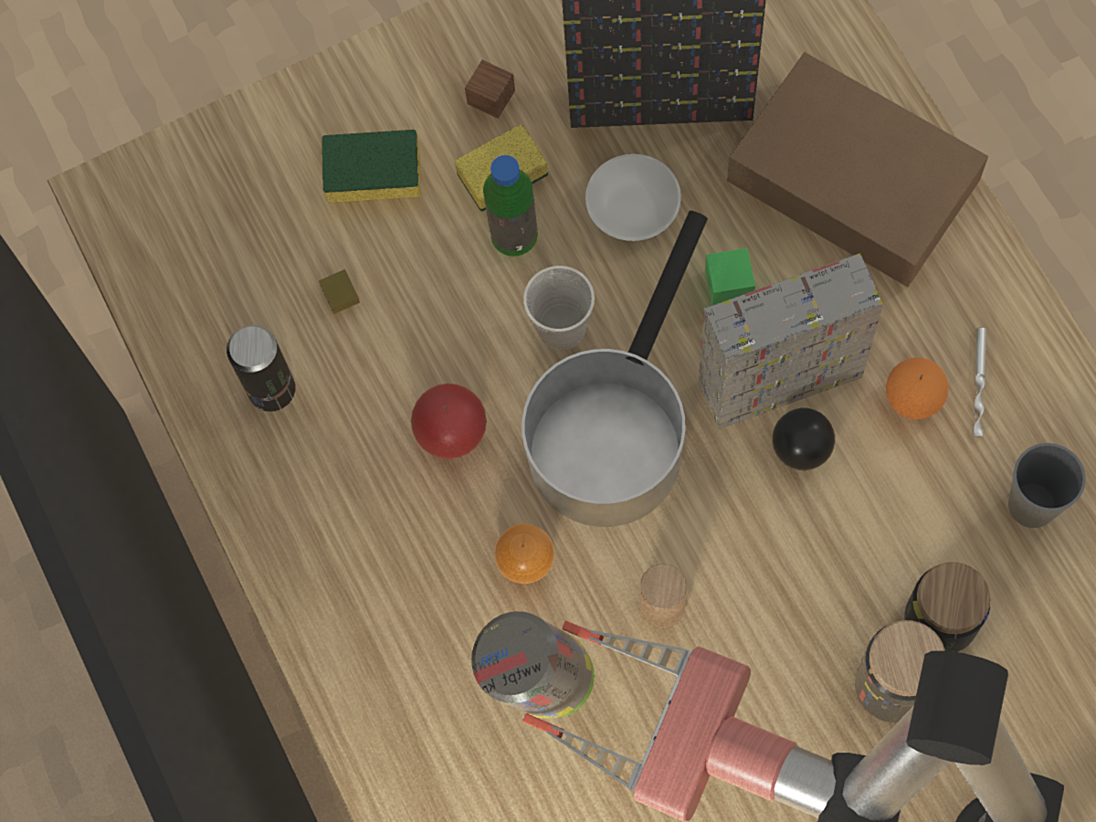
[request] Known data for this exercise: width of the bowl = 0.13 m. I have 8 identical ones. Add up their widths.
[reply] That comes to 1.04 m.
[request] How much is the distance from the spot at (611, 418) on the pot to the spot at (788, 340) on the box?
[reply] 0.33 m
